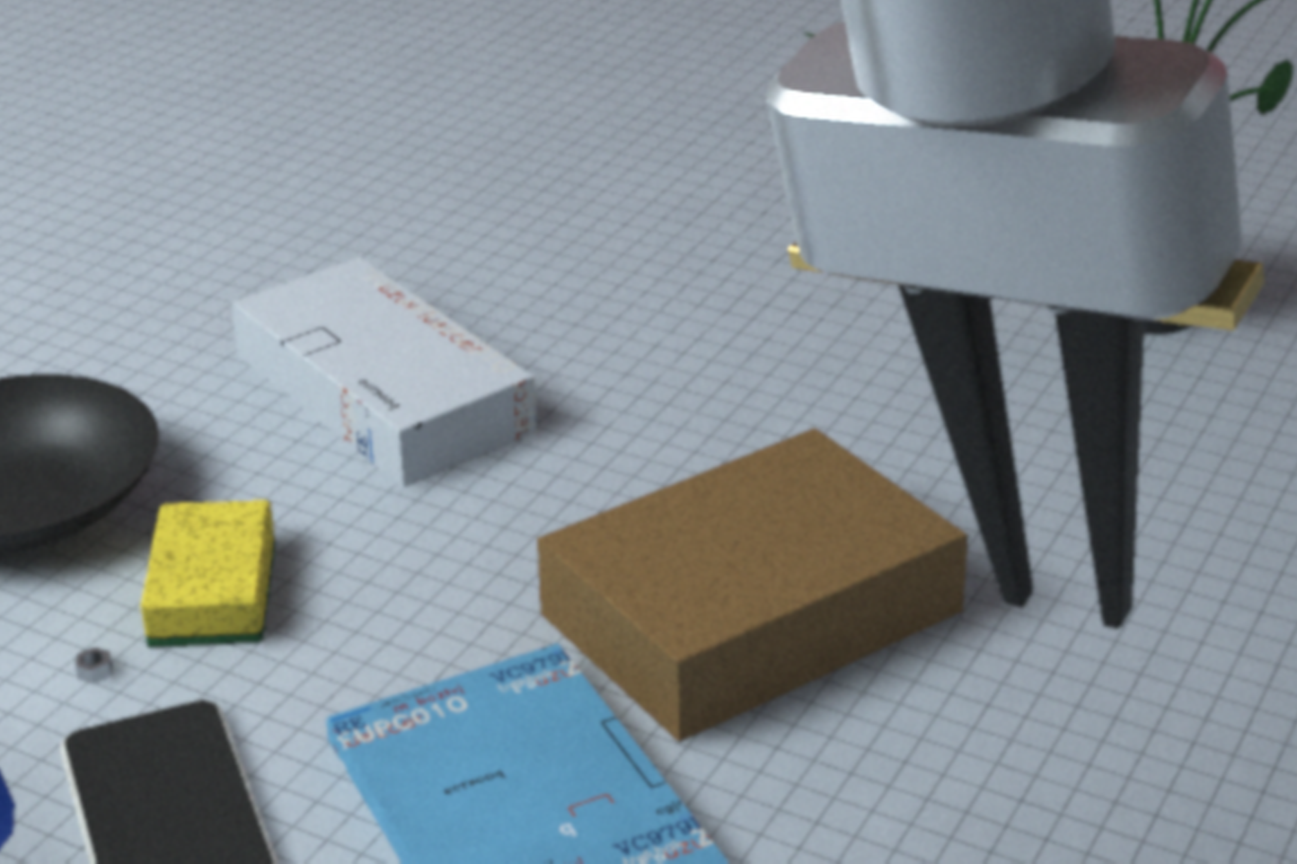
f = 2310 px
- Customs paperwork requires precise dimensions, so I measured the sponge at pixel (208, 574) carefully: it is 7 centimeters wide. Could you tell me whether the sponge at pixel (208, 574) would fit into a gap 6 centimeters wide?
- No
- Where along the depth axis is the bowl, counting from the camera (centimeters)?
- 146 centimeters
